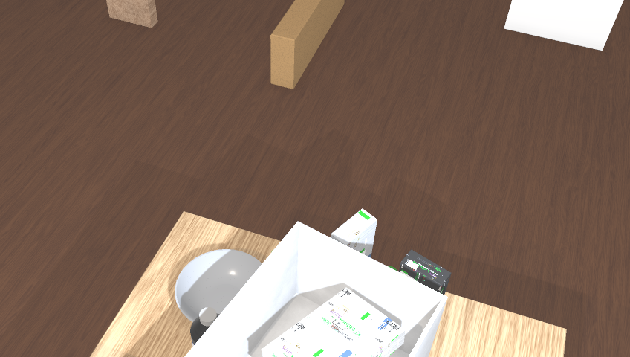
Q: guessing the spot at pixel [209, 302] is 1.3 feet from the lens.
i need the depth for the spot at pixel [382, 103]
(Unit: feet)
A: 9.8 feet.
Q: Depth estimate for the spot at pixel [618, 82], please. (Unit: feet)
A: 10.4 feet.
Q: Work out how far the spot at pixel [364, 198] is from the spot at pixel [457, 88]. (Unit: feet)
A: 2.7 feet.
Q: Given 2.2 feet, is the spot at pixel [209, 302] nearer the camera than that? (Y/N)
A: N.
